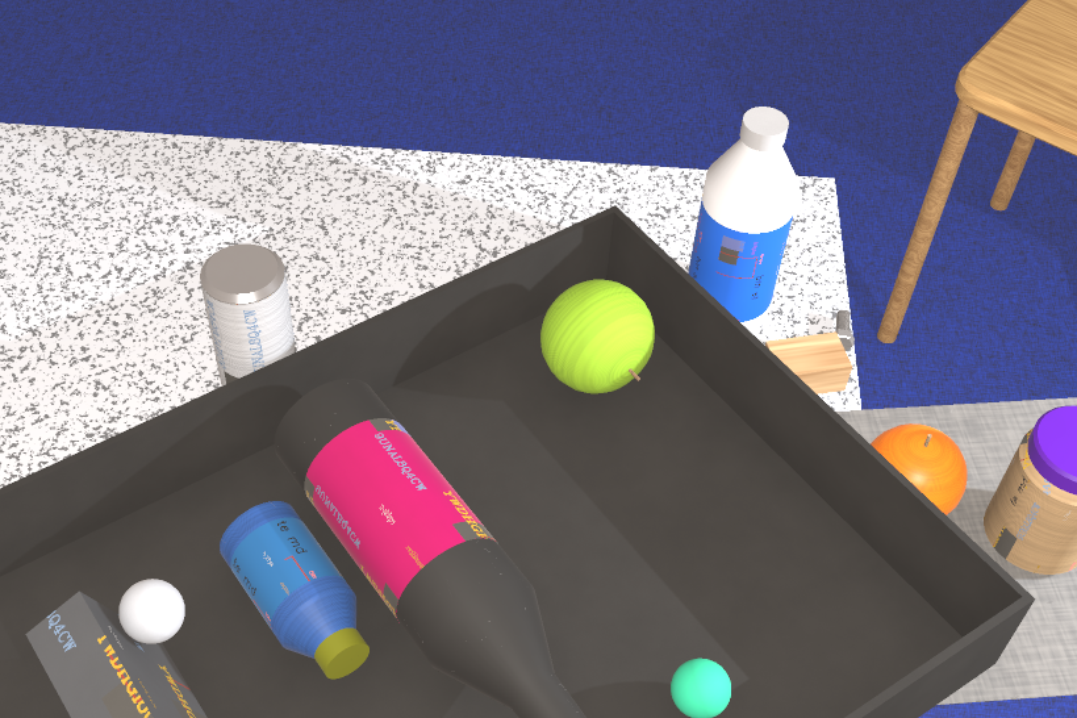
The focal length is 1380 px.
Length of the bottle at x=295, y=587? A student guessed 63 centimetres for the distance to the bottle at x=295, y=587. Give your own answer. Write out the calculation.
Distance from the camera ≈ 82.9 cm
Endpoints: (246, 511), (352, 671)
Size in the image = √((352 − 246)² + (671 − 511)²) = 192 px
Physical size = distance from the camera × size in the image / focal length = 82.9 × 192 / 1380 = 11.5 cm
